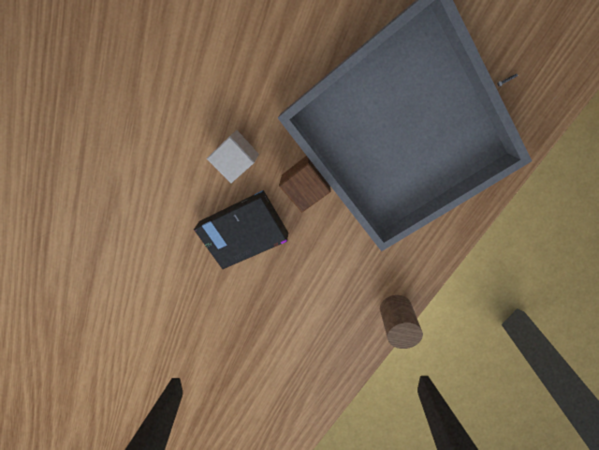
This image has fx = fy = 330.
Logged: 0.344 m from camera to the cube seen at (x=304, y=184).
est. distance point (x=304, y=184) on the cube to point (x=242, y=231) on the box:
0.098 m
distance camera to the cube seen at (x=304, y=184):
0.344 m
